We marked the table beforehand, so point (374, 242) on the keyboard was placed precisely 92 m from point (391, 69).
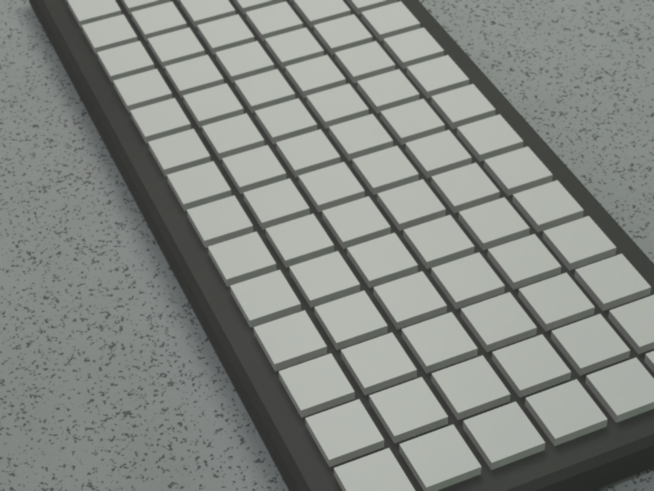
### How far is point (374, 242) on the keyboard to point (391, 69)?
Roughly 92 mm. The 92 m figure must have the wrong number or unit.

